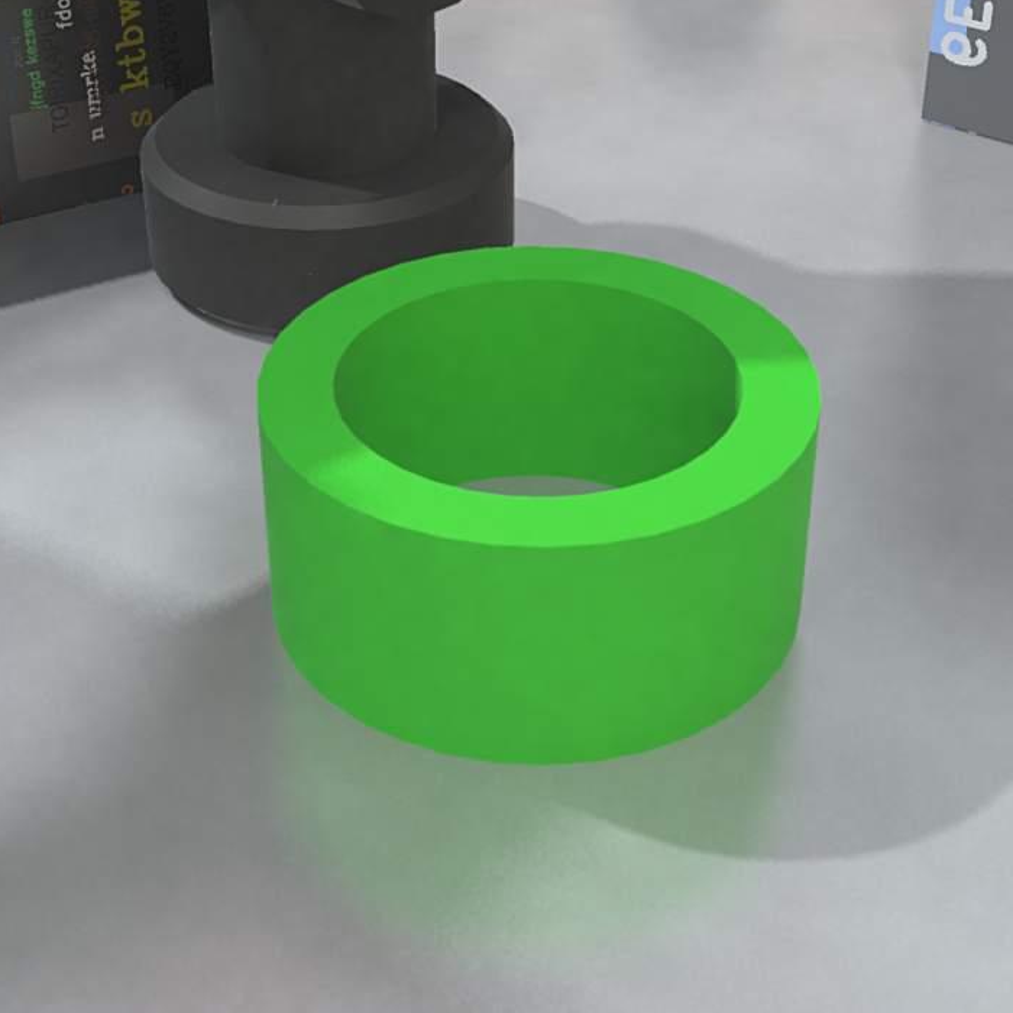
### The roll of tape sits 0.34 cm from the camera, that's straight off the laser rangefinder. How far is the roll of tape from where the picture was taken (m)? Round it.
Roughly 0.34 m. The 0.34 cm figure must have the wrong number or unit.

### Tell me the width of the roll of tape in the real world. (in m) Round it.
Around 0.1 m across.

